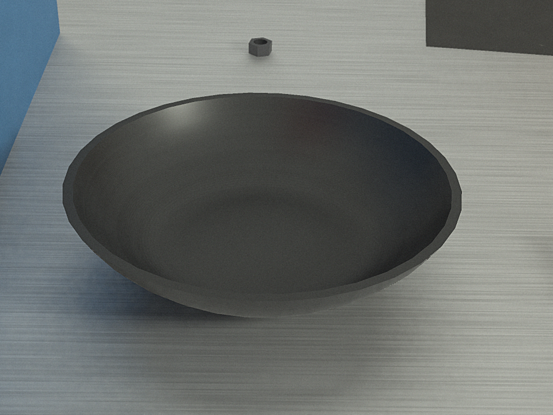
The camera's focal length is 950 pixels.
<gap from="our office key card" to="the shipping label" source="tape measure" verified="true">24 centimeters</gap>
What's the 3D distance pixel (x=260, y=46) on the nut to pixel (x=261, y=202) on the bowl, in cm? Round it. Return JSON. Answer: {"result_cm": 13}
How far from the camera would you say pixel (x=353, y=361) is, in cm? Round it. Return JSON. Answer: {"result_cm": 26}
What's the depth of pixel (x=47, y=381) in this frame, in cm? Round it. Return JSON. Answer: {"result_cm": 25}
